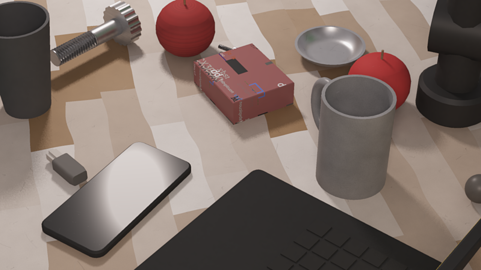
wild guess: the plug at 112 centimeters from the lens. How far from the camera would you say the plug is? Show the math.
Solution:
Real size ≈ 2.0 cm
Opposite edges: (59, 174), (73, 158)
Apparent size = sqrt((73 - 59)^2 + (174 - 158)^2) = 21 px
Focal length ≈ 960 px
Depth = focal length * real size / apparent size = 960 * 2.0 / 21 = 91.4 cm
